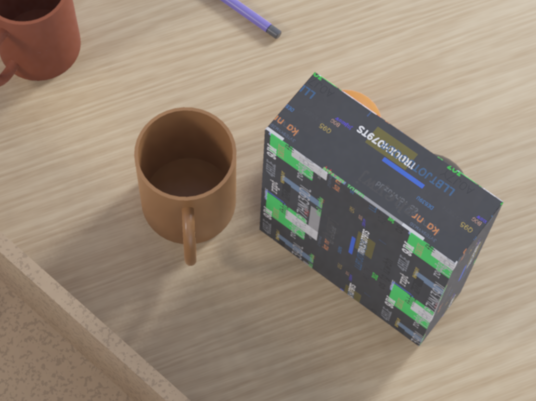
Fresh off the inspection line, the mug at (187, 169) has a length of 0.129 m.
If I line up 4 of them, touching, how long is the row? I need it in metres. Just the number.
0.516

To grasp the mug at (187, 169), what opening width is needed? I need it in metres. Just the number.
0.081

